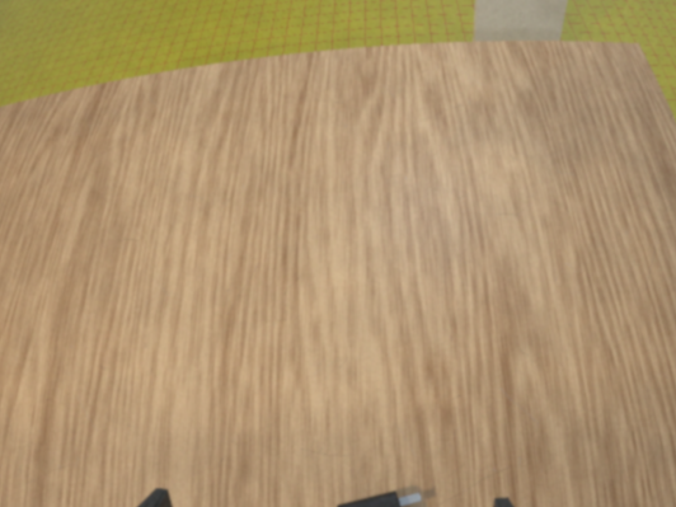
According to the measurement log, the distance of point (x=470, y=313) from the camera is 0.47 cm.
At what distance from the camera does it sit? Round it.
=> Roughly 0.47 m. The 0.47 cm figure must have the wrong number or unit.
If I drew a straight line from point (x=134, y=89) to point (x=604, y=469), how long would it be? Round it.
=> Approx. 0.69 m.
